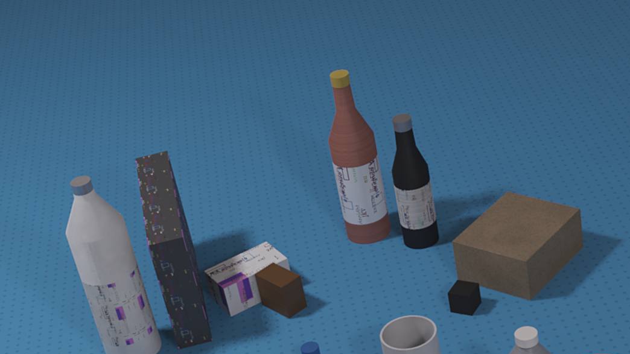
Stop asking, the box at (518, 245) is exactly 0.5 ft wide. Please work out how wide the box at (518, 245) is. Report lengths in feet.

0.5 ft.

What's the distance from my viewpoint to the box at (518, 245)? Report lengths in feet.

Roughly 5.9 ft.

